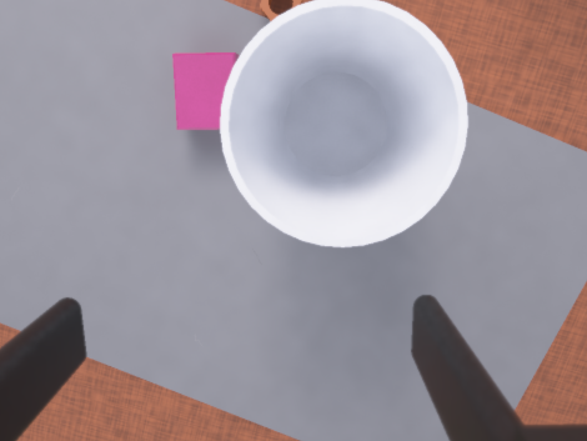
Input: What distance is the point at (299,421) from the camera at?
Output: 12 inches.
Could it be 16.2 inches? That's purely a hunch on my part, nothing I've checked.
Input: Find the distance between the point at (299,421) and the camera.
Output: 12 inches.
